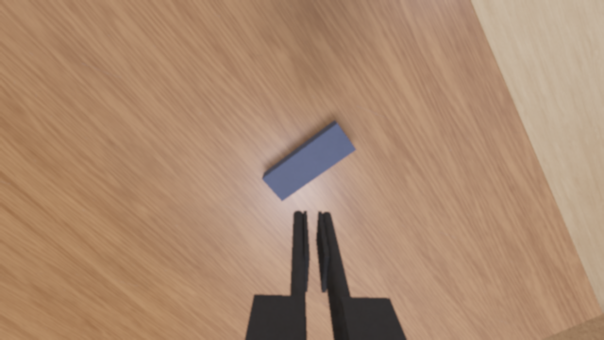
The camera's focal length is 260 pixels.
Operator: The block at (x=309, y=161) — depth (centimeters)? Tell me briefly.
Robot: Around 21.8 centimetres.
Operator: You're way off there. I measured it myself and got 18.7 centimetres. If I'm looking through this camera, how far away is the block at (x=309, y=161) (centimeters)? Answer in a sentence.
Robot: The depth is 18.7 centimetres.
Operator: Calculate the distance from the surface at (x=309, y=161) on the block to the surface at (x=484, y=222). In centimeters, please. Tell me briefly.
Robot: Straight line: 16.3 centimetres.
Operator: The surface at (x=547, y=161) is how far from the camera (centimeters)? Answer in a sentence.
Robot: That's 107.3 centimetres.
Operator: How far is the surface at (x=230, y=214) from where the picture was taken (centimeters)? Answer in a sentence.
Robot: The depth is 21.7 centimetres.
